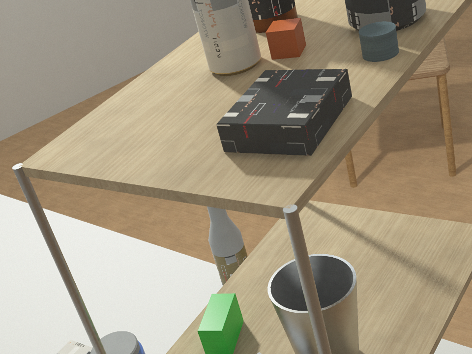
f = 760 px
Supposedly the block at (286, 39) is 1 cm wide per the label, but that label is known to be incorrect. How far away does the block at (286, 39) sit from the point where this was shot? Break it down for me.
True size ≈ 3.7 cm
Opposite edges: (268, 42), (304, 35)
Size in pixels = √((304 − 268)² + (42 − 35)²) = 37 px
Depth = focal length × true size ÷ size in pixels = 760 × 3.7 ÷ 37 = 76.0 cm
